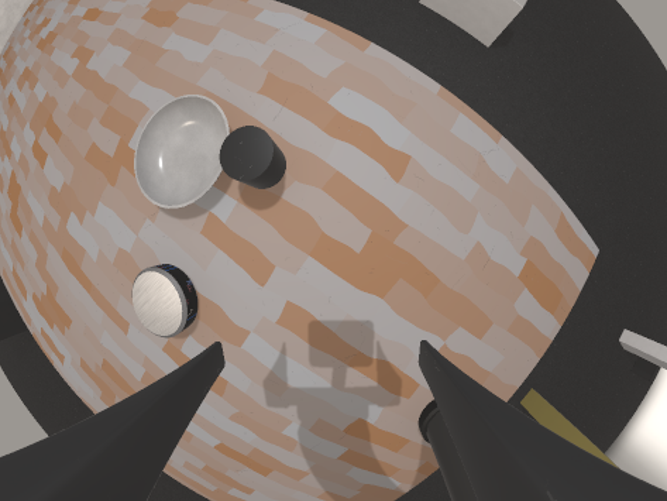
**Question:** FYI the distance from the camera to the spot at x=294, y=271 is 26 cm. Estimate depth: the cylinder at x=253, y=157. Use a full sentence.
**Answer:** The cylinder at x=253, y=157 is at a depth of 19.7 cm.

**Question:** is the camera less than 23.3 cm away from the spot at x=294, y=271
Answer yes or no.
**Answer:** no

